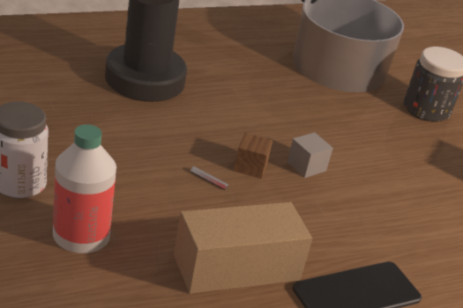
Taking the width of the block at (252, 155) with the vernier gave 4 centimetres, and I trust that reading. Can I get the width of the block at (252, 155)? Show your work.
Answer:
Actual span = 4.0 cm (as stated)
No estimate is needed, so the answer is 4.0 cm.
